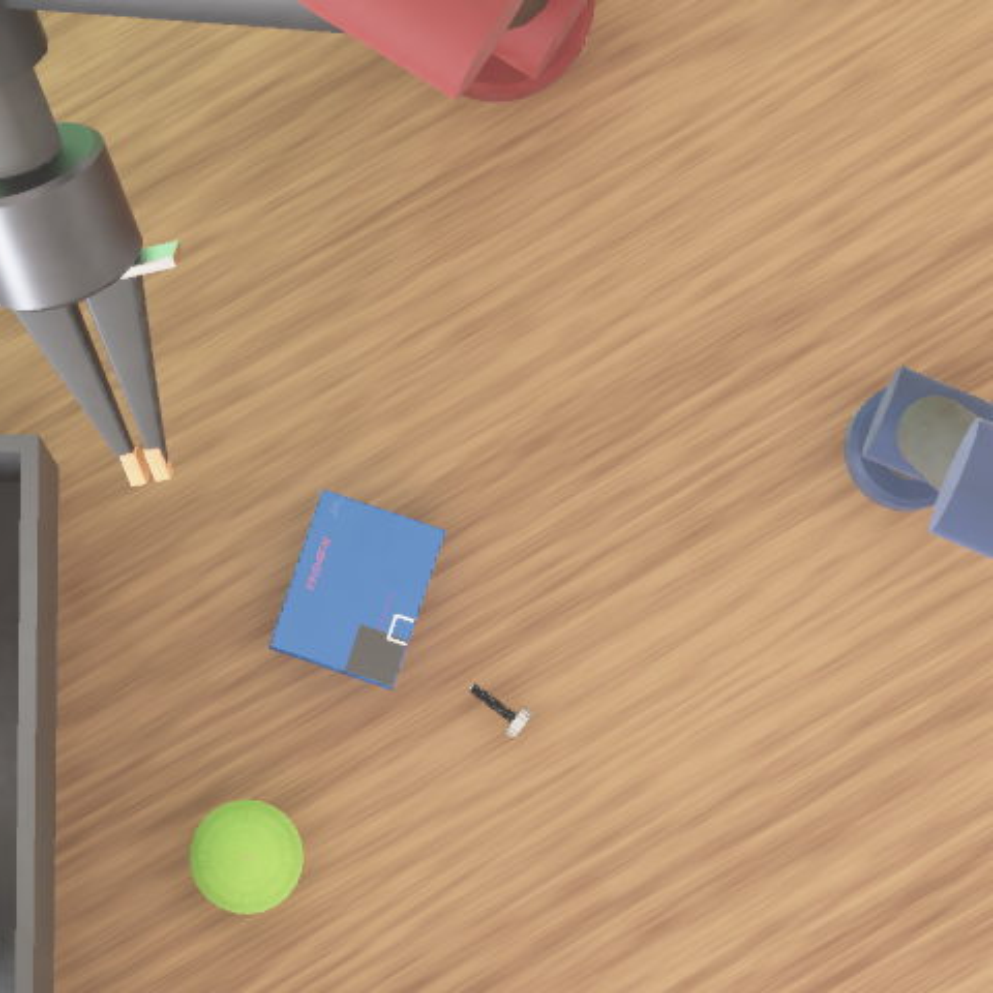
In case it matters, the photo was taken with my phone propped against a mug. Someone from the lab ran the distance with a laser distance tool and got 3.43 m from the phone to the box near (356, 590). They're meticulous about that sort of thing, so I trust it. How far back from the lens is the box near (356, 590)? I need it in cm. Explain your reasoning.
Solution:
Distance ≈ 343.0 cm (your figure)
So the depth is 343.0 cm.
